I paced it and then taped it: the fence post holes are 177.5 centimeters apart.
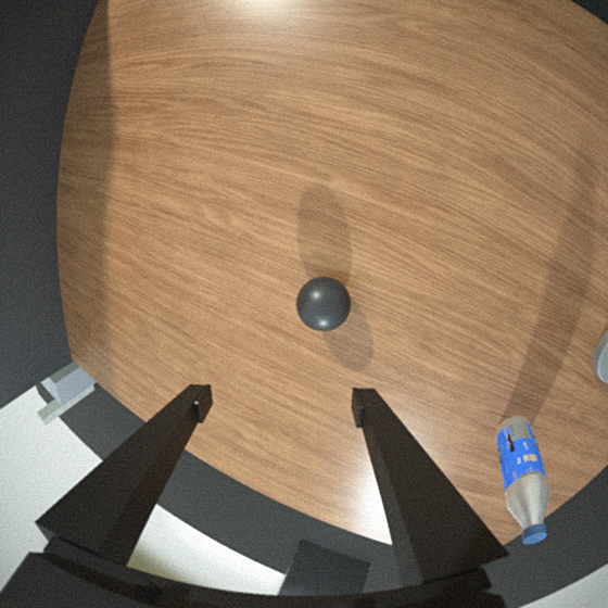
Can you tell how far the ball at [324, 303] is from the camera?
Approximately 33.3 centimeters
